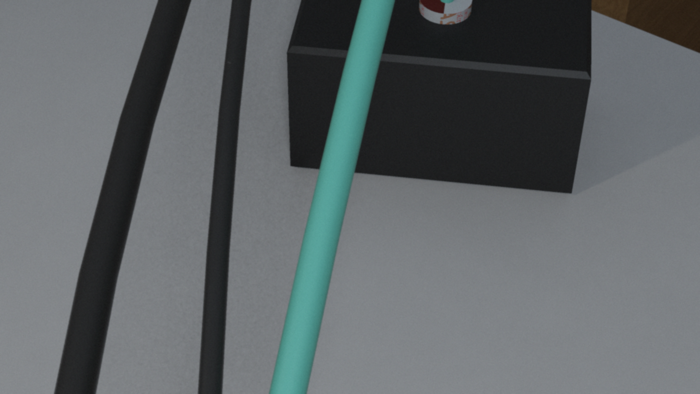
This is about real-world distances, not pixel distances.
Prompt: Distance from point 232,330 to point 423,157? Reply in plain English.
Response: The Euclidean distance from point 423,157 to point 232,330 measures 109 millimeters.

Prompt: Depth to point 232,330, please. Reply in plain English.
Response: The camera depth at point 232,330 is 485 millimeters.

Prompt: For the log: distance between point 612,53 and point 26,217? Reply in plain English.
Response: A straight line from point 612,53 to point 26,217 would be 272 millimeters long.

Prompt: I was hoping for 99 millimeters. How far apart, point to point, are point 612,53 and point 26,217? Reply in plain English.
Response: A straight line from point 612,53 to point 26,217 would be 272 millimeters long.

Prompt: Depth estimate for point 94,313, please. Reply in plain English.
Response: Point 94,313 sits 211 millimeters from the camera.

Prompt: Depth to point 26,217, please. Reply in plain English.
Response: Relative to the camera, point 26,217 sits at a depth of 527 millimeters.

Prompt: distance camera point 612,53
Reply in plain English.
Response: The distance from the camera to point 612,53 is 607 millimeters.

